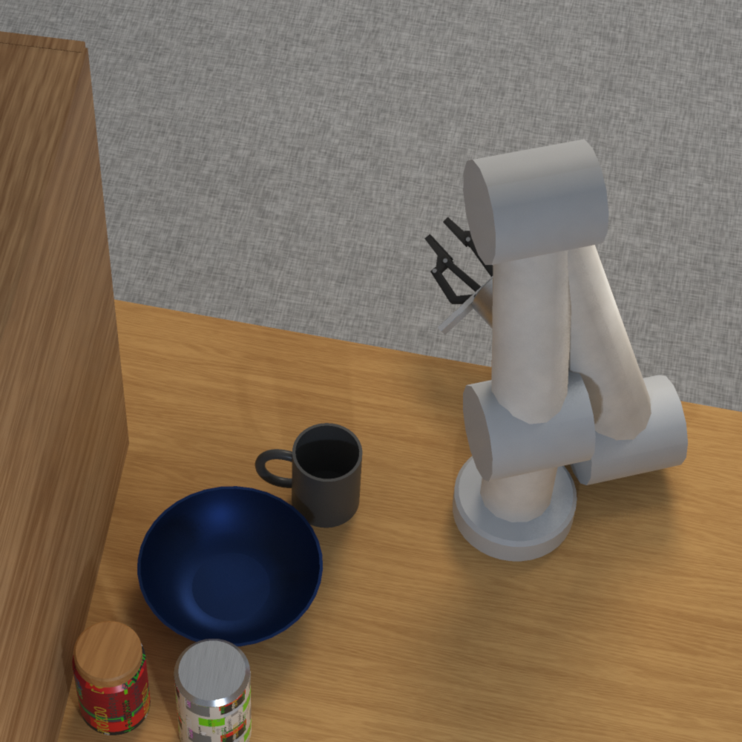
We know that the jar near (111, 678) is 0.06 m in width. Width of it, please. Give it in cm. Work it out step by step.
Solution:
Physical size ≈ 6.0 cm (given)
So the width is 6.0 cm.
